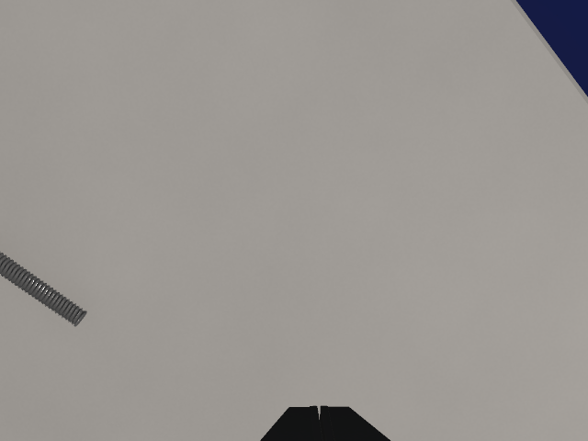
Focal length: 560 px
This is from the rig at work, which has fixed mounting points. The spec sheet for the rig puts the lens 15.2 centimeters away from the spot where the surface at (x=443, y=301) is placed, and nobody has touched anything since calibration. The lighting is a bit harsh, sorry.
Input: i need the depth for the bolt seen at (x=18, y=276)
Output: 14.2 centimeters
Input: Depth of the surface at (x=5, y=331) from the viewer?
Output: 15 centimeters
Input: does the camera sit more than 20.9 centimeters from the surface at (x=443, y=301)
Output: no
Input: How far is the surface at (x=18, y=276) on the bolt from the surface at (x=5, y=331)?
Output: 1.9 centimeters
